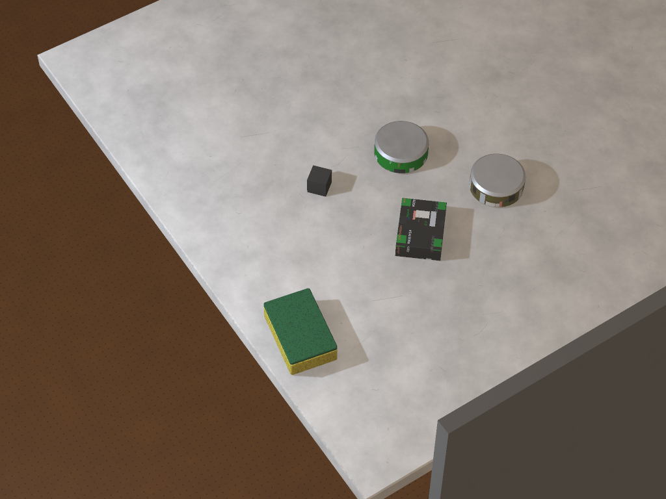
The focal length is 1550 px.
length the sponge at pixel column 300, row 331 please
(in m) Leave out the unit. 0.12
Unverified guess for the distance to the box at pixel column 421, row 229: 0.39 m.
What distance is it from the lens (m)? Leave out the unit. 2.34
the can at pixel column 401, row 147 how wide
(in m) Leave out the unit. 0.08
